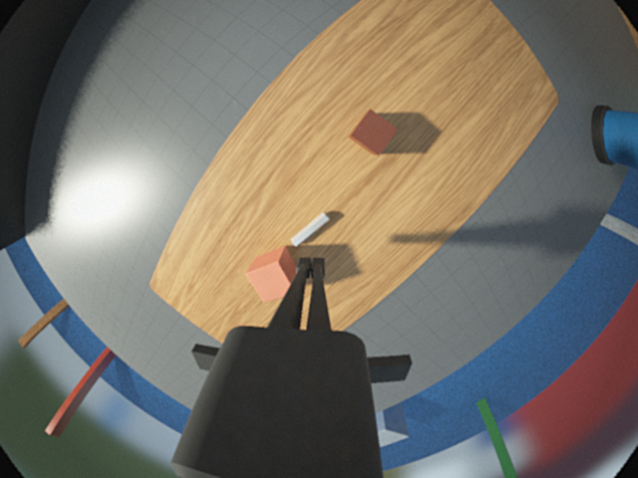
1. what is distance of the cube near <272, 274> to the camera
~8 in
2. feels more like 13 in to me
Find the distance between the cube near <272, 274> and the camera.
~8 in
